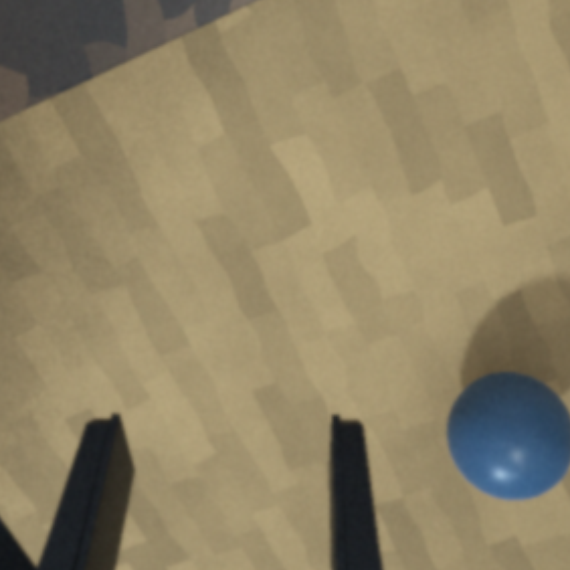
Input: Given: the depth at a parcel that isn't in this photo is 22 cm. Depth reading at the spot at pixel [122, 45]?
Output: about 21.4 cm
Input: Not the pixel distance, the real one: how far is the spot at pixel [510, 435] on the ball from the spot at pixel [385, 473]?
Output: about 6.5 cm
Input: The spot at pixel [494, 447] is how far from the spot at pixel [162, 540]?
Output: about 13.9 cm
